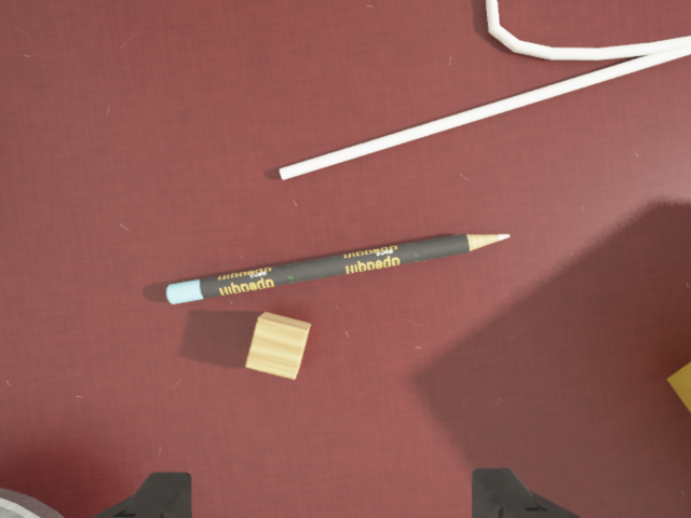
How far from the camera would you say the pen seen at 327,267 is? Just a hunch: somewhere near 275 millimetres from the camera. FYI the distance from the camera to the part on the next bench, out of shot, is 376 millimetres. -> 213 millimetres.
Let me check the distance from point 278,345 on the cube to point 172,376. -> 57 millimetres.
